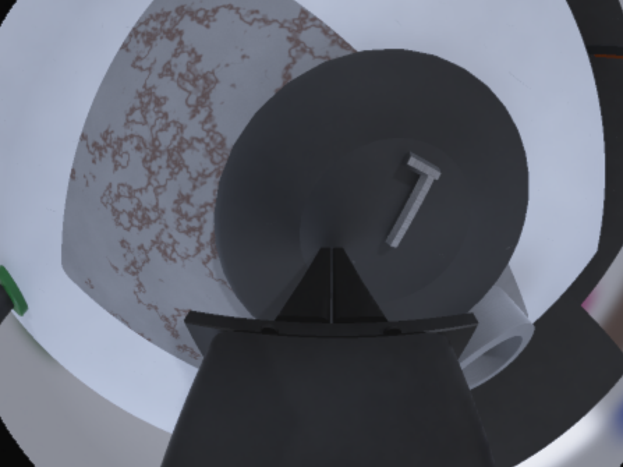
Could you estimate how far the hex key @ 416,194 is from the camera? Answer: 10.6 cm or so.
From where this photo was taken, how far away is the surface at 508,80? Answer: It's about 8.3 cm away.
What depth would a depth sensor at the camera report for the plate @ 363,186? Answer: Close to 10.9 cm.
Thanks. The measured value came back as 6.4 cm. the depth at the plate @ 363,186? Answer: You said it's 6.4 cm.
